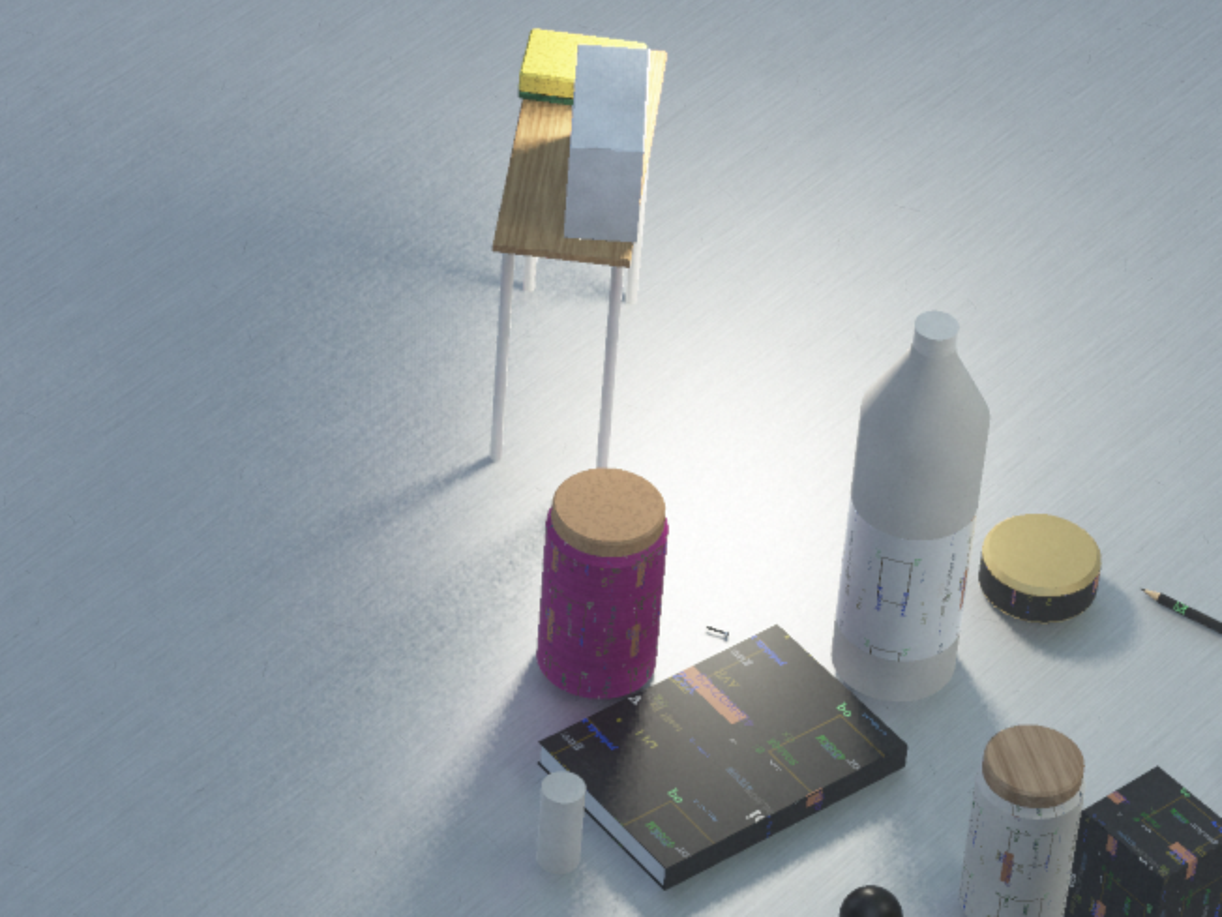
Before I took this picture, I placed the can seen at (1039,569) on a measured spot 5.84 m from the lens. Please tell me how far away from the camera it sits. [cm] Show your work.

Depth ≈ 584.0 cm (given)
There's nothing to calculate: the depth is 584.0 cm.
